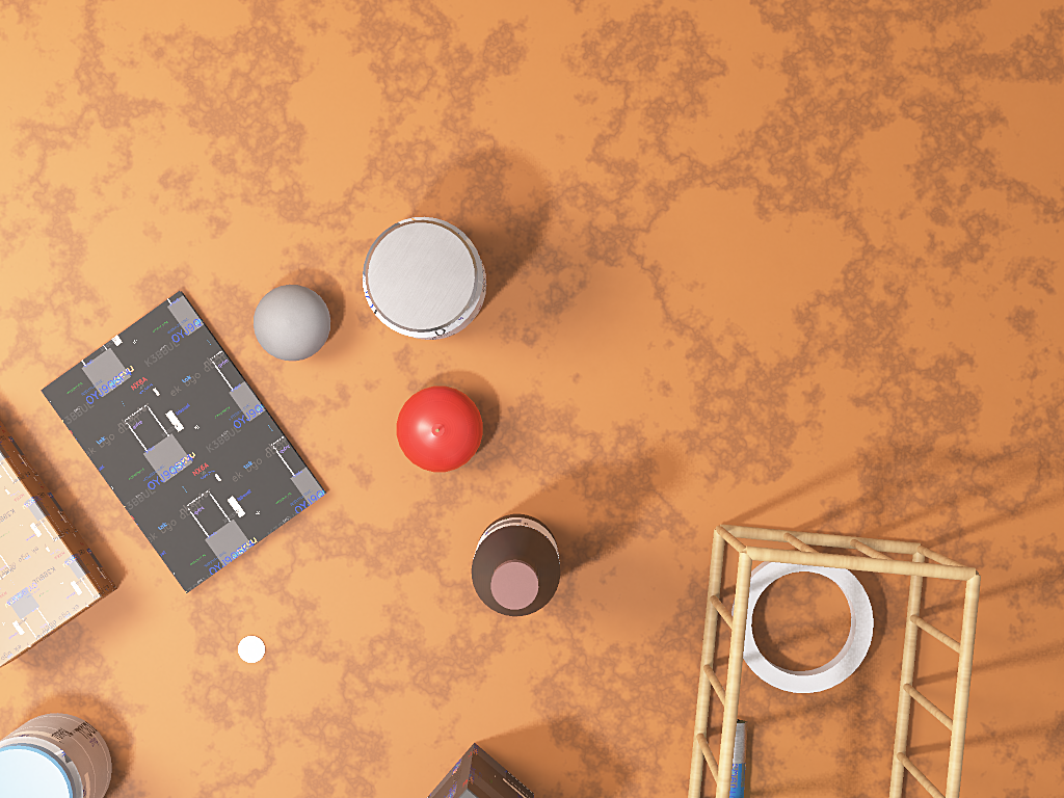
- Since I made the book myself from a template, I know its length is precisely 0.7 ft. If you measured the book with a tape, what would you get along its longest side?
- 0.7 ft end to end.
